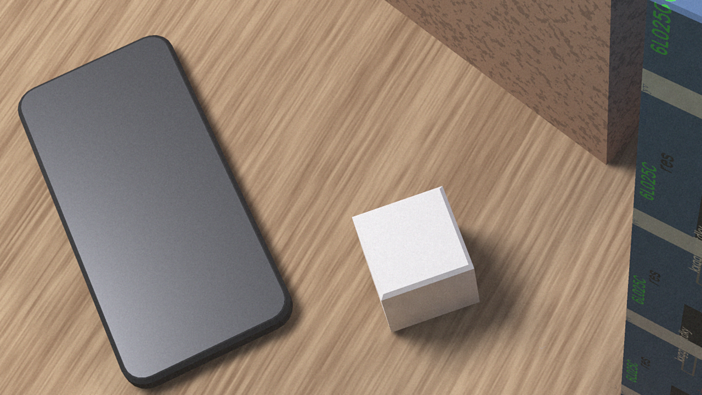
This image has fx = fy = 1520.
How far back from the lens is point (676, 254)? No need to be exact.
About 36 cm
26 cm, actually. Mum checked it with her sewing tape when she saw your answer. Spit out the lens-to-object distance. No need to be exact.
26 cm
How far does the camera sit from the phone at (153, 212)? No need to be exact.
About 42 cm
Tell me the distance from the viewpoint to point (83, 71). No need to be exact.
About 45 cm
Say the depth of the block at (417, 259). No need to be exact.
About 38 cm
